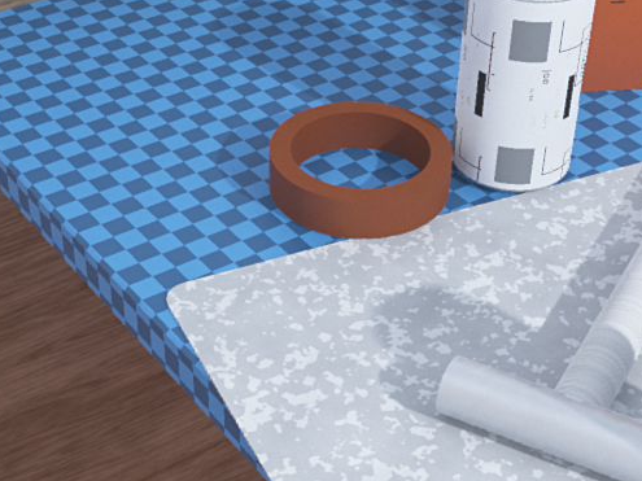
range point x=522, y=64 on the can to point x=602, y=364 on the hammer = 176 millimetres.
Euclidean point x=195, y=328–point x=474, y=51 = 207 millimetres.
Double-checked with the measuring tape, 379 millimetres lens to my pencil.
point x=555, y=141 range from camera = 737 millimetres.
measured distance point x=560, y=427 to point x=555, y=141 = 207 millimetres.
